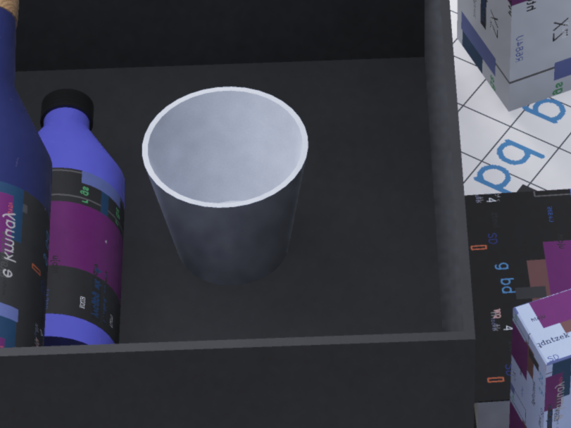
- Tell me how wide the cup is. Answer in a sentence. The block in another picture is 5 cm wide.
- Width-wise, the cup comes in at 8 cm.
